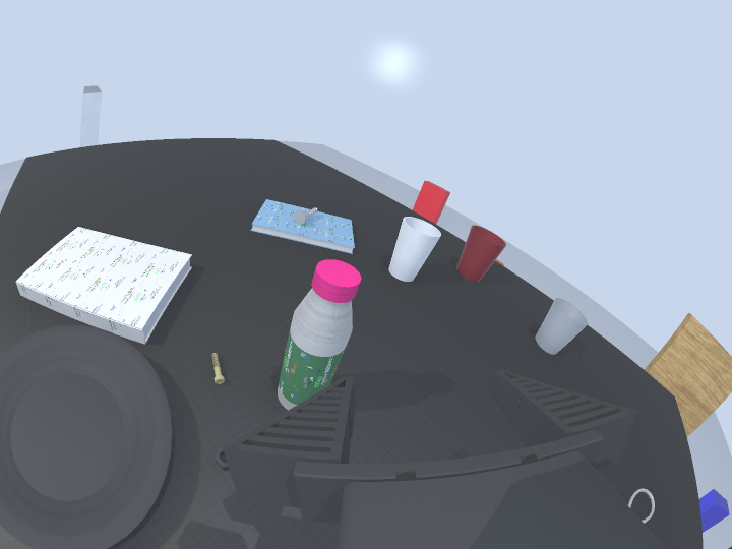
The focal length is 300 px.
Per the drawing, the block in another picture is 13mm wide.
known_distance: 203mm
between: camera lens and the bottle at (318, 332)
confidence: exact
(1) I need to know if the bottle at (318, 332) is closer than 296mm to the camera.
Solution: Yes
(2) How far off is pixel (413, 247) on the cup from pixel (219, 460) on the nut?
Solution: 404mm
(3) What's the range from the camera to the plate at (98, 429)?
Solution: 155mm
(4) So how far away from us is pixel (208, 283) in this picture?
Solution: 359mm
